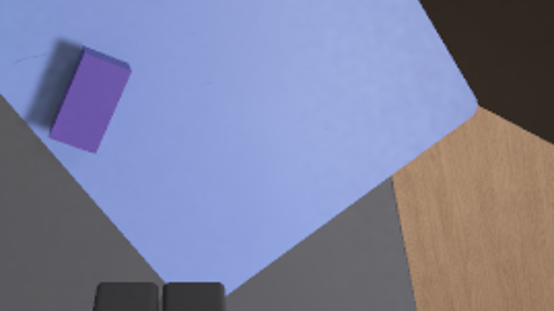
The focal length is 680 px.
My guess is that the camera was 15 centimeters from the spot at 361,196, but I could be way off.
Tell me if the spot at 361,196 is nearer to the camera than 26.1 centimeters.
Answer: no
